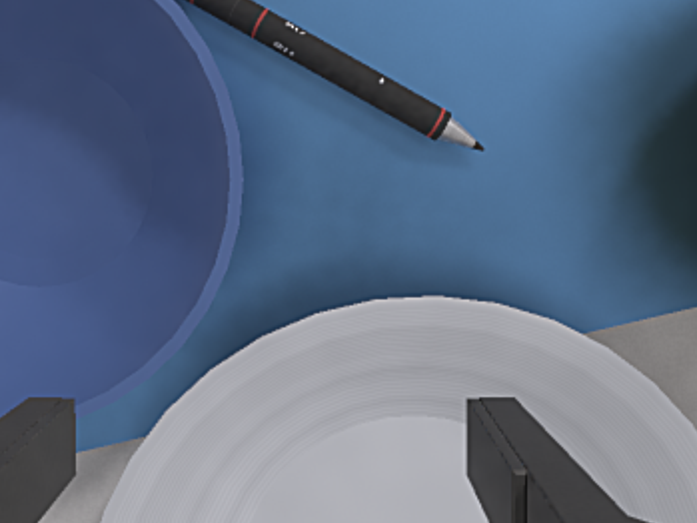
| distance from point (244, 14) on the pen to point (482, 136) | 75 millimetres |
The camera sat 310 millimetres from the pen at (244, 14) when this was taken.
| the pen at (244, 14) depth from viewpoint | 310 millimetres |
